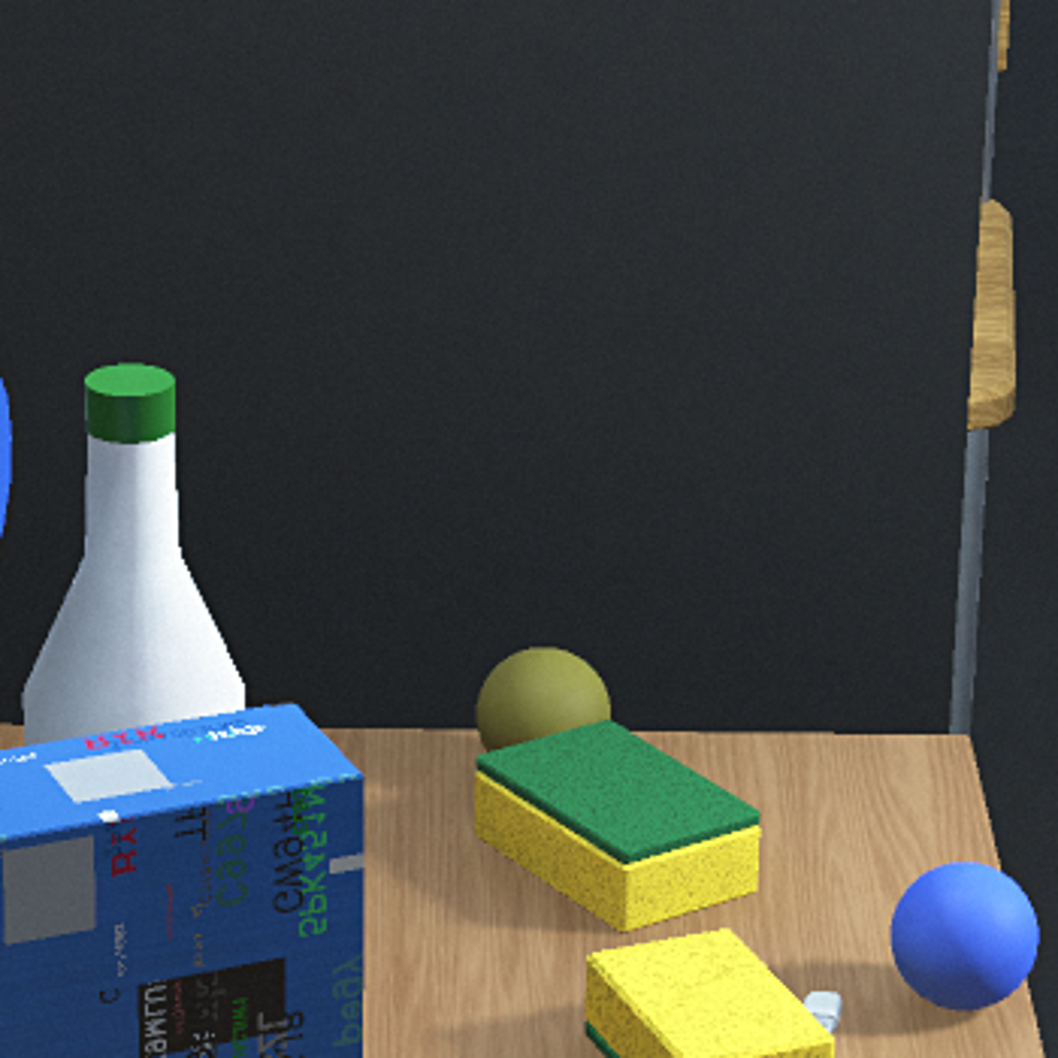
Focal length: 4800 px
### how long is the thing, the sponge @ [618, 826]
Around 12 centimeters, longest side.

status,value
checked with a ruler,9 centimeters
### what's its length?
9 centimeters.

